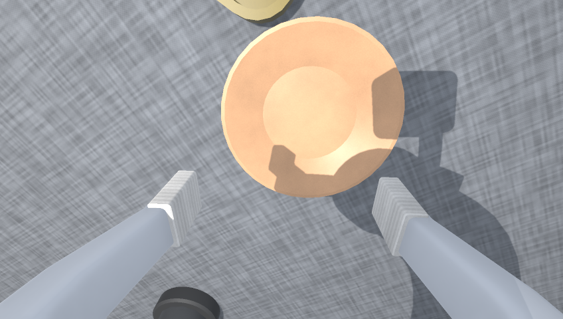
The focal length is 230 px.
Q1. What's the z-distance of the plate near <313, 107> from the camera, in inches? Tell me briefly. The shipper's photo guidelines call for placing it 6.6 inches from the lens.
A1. Somewhere near 8.2 inches.

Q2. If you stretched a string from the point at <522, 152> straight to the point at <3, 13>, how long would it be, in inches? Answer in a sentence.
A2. I'd say 18.6 inches.

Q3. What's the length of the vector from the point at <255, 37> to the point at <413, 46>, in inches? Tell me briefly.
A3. Around 5.1 inches.

